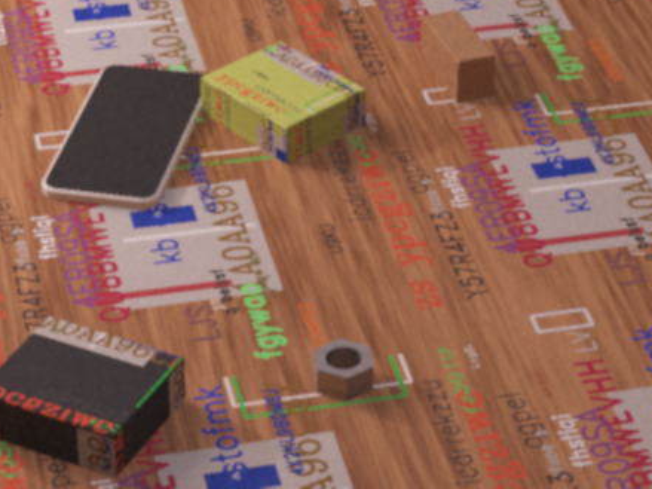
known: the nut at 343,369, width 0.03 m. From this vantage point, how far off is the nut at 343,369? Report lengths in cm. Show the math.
Actual span: about 3.0 cm (from the question)
Edges: (314, 370), (373, 370)
Span in pixels = 373 - 314 = 59 px
Focal length: about 2710 px
Depth = focal length * actual span / span in pixels = 2710 * 3.0 / 59 = 137.8 cm
